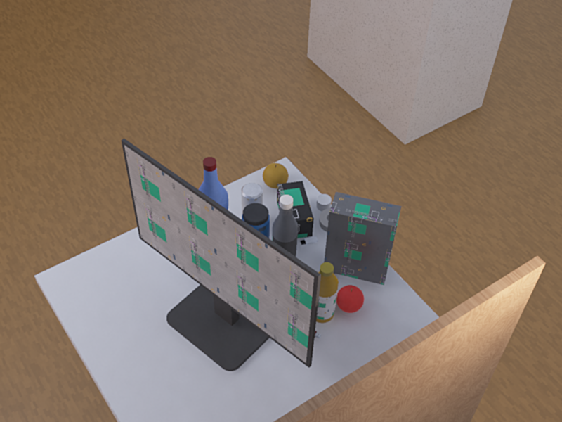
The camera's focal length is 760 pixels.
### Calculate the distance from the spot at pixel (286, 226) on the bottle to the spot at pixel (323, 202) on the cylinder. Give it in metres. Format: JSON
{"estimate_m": 0.26}

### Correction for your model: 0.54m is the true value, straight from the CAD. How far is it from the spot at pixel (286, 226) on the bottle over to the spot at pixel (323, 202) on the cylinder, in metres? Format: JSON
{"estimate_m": 0.54}

